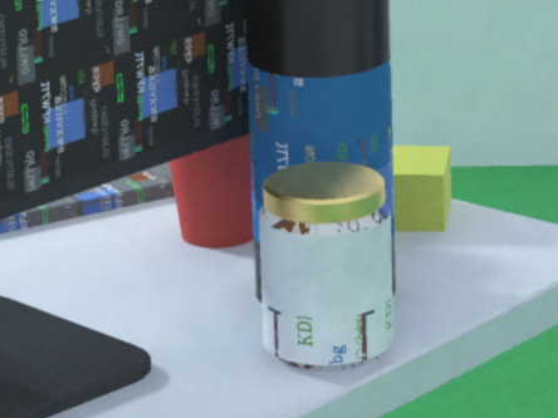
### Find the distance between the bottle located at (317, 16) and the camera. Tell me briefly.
2.09 m.

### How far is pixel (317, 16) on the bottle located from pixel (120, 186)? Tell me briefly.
About 0.32 m apart.

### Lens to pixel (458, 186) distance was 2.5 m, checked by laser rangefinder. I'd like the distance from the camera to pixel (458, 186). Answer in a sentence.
The camera is 2.5 m from pixel (458, 186).

